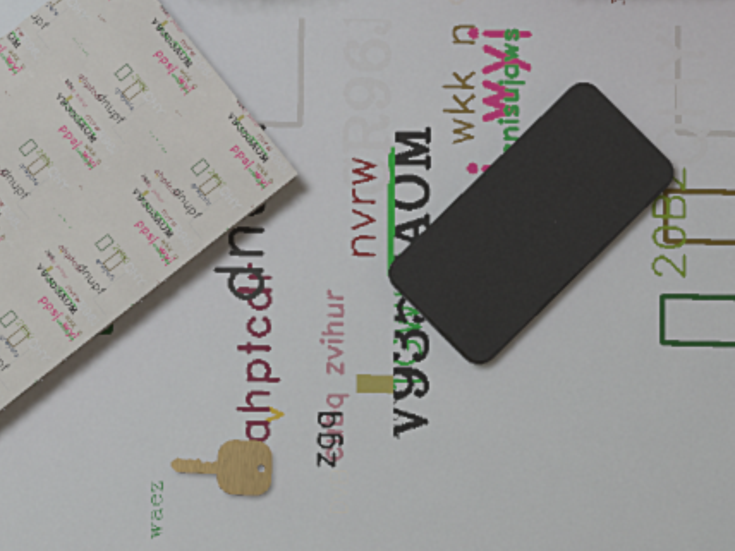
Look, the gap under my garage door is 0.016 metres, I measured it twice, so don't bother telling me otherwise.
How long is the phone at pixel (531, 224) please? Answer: Roughly 0.14 metres.
